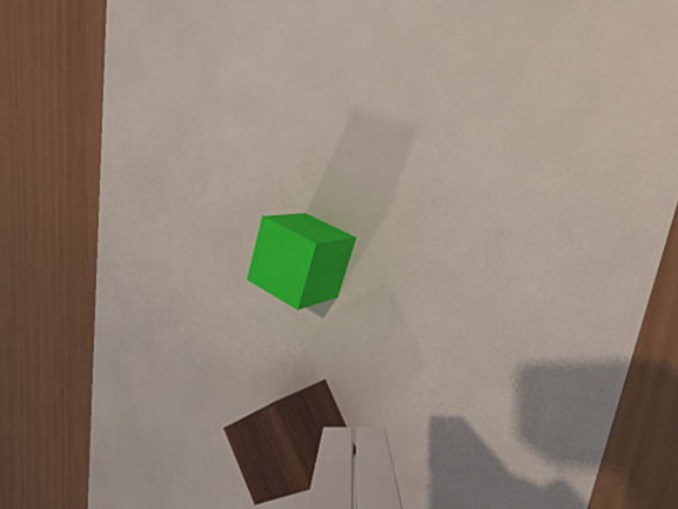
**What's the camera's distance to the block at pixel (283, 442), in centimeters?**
I'd estimate 22.2 centimetres.

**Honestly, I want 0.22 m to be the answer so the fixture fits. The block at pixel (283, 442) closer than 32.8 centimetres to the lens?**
Yes

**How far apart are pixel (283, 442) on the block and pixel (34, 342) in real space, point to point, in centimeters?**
I get 29 centimetres.

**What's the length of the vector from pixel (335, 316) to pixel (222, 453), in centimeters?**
That's roughly 12.2 centimetres.

